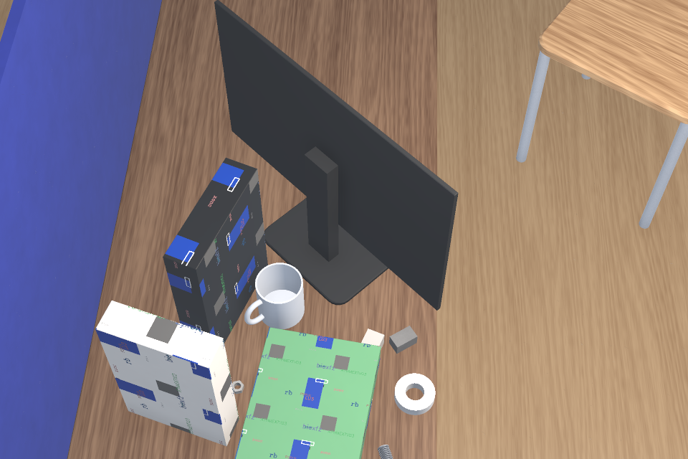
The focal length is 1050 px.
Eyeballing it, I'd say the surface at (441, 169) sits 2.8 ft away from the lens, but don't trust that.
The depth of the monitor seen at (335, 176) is 5.7 ft.
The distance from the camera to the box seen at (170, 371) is 5.2 ft.
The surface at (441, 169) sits 9.6 ft from the camera.
